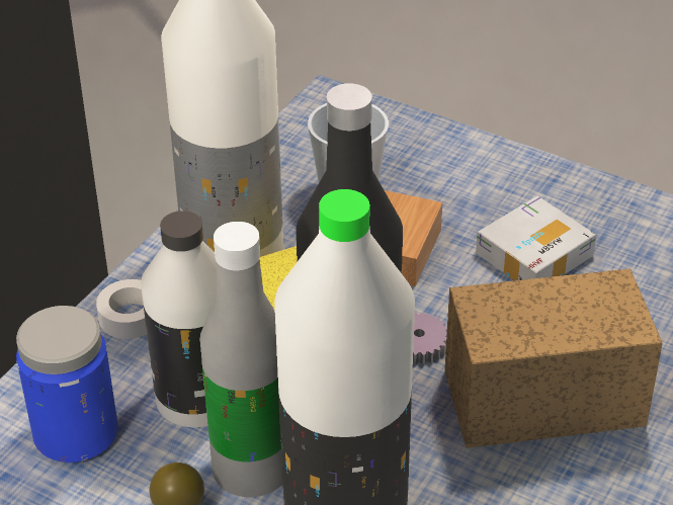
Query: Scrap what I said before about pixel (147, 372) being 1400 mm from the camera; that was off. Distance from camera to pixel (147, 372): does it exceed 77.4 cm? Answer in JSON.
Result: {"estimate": true}
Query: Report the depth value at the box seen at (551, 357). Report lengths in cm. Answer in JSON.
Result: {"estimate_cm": 110}
